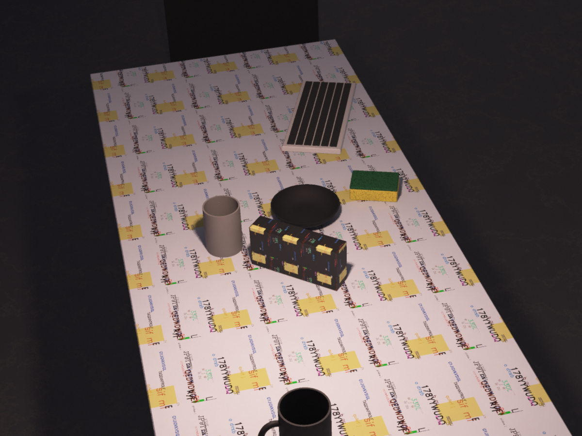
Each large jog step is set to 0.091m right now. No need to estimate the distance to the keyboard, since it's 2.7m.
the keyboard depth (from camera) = 2.7m
